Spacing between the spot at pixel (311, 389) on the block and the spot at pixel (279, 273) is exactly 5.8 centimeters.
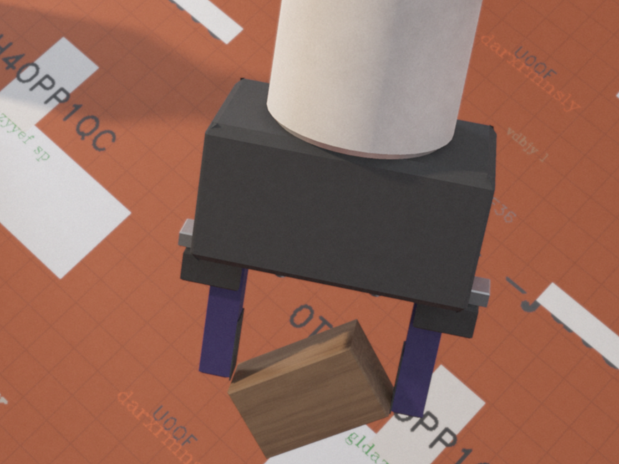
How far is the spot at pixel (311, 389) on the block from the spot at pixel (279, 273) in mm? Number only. 58
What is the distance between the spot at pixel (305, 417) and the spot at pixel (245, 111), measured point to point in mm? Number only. 121
